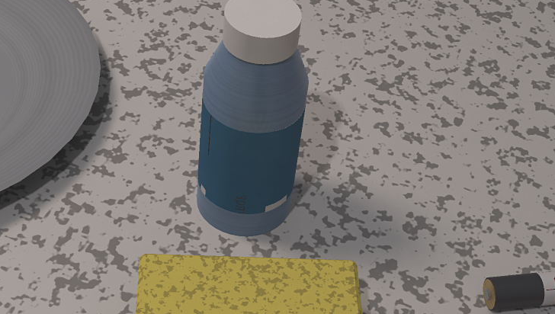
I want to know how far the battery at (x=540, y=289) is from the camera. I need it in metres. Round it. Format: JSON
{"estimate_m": 0.46}

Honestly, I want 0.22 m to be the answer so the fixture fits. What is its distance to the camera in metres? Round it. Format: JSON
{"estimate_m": 0.46}

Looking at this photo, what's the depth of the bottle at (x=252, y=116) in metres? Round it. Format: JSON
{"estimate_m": 0.43}

